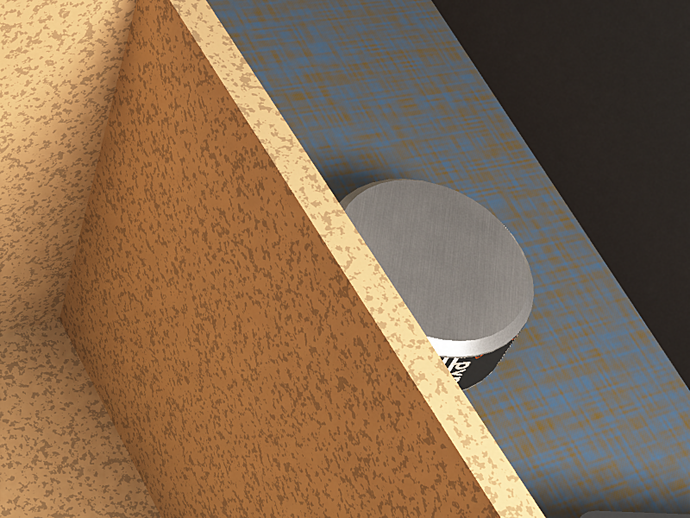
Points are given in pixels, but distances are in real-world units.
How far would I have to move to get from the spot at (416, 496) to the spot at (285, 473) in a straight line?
6.3 cm
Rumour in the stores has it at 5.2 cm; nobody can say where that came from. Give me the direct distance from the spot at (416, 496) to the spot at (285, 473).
6.3 cm
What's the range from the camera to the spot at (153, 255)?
41.2 cm
